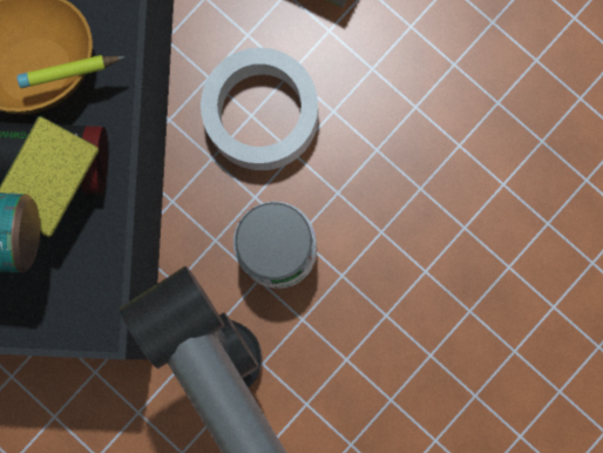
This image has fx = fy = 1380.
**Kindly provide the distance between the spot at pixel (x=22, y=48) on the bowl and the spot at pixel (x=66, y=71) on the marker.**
My estimate is 91 mm.

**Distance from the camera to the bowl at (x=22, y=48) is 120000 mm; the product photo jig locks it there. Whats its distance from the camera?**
I think there's been a mix-up: it looks like 1295 mm, not 120000 mm.

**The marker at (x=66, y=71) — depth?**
About 1226 mm from the camera.

